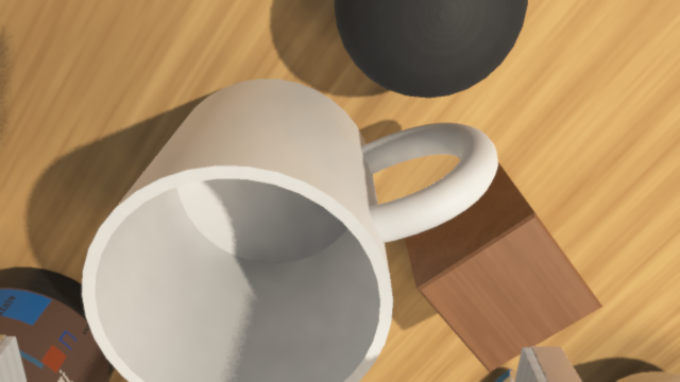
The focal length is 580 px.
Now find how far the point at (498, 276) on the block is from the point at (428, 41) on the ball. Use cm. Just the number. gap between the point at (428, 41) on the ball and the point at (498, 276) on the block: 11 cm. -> 11
